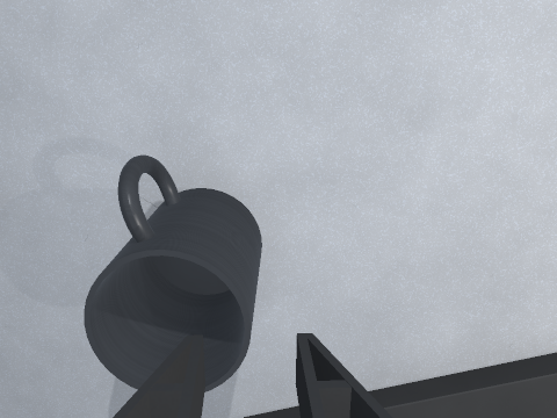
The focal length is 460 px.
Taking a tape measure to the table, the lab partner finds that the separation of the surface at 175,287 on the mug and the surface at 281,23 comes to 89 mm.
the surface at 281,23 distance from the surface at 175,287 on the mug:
89 mm.
